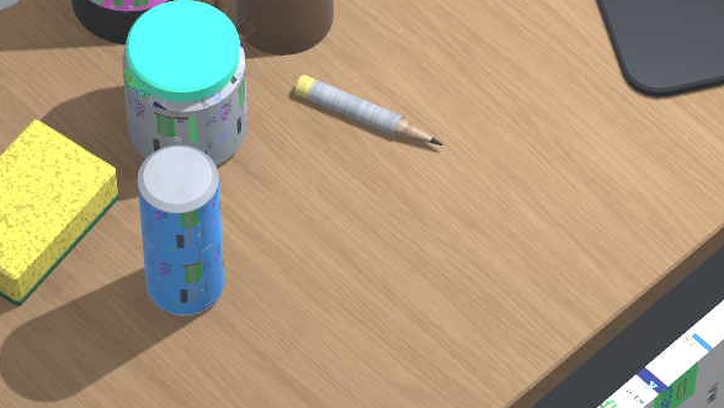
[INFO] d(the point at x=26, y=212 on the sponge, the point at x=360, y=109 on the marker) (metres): 0.25
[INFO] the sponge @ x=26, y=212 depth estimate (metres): 2.84
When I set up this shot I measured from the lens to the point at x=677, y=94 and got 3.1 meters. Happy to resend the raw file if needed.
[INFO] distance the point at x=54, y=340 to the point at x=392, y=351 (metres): 0.24
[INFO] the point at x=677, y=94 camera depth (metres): 3.1
